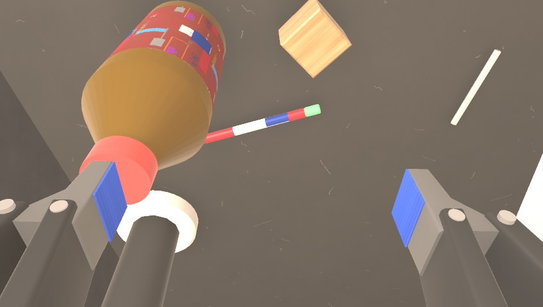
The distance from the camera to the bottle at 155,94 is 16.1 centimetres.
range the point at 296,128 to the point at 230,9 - 11.9 centimetres
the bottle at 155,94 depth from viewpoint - 16.1 centimetres
